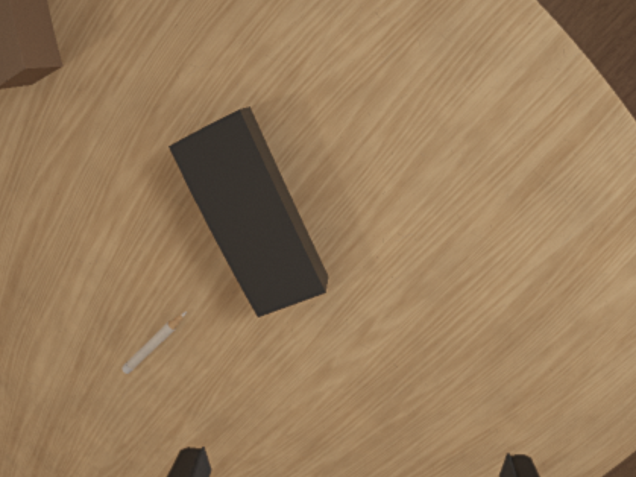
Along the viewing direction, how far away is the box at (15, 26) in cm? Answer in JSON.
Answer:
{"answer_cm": 26.8}
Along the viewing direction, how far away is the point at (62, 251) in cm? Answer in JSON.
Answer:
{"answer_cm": 38.8}
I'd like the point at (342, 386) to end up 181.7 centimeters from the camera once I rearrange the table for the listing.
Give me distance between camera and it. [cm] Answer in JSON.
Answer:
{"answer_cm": 41}
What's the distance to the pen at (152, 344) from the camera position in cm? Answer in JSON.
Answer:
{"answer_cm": 40.1}
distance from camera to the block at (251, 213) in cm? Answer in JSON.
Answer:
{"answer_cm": 32.6}
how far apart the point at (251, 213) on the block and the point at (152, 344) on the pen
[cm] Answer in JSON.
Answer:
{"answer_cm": 17.7}
